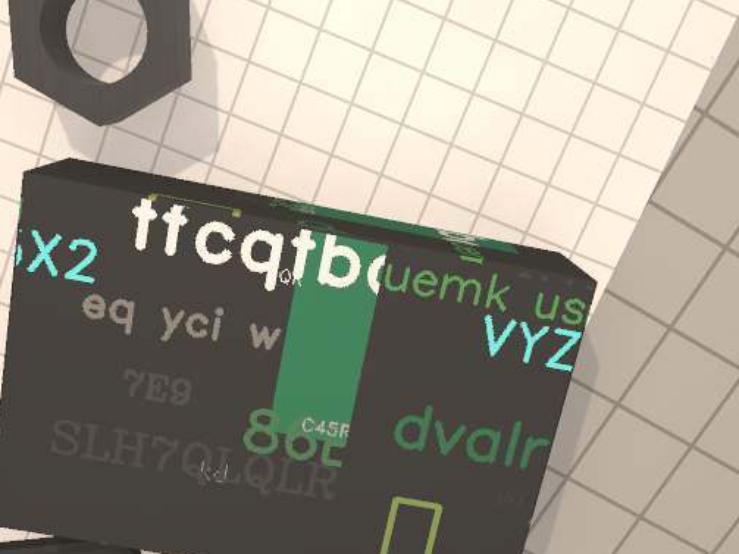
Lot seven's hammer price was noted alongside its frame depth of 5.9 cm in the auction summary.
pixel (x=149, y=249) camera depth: 19.5 cm.
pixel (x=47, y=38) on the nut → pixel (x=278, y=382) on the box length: 9.9 cm.
